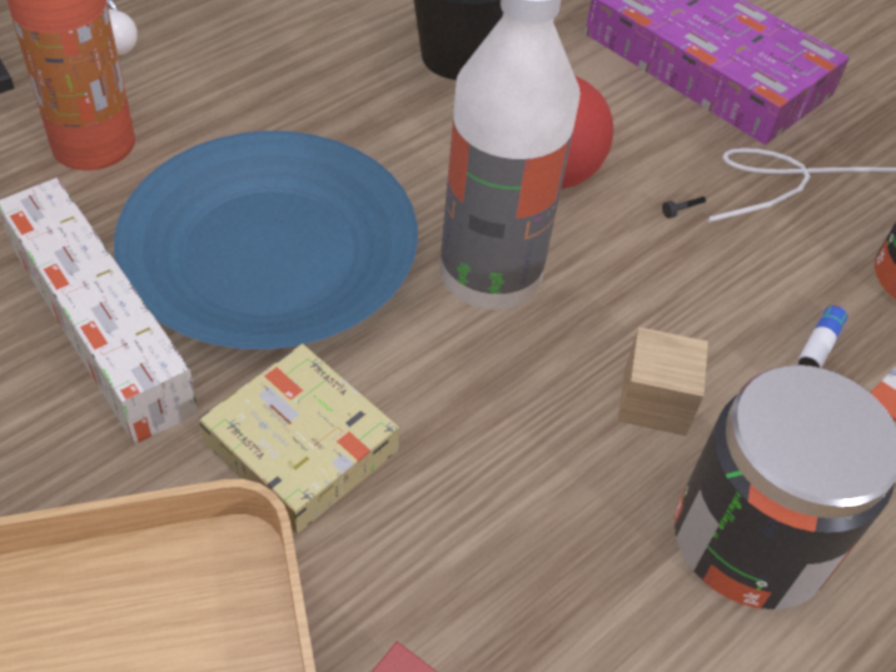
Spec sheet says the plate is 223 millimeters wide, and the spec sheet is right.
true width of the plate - 223 millimeters
